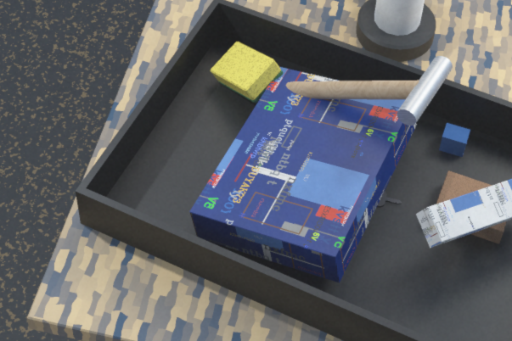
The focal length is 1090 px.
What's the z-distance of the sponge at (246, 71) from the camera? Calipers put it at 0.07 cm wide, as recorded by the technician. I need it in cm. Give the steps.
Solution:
0.07 cm can't be right, so I'll go by the picture.
True size ≈ 6.7 cm
Opposite edges: (230, 89), (262, 54)
Apparent size = √((262 − 230)² + (89 − 54)²) = 47 px
Depth = focal length × true size ÷ apparent size = 1090 × 6.7 ÷ 47 = 155.4 cm
